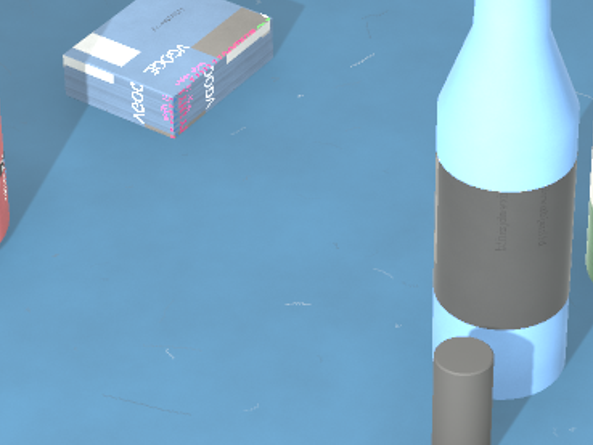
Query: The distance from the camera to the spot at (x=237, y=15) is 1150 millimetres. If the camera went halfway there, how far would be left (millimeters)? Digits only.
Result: 575
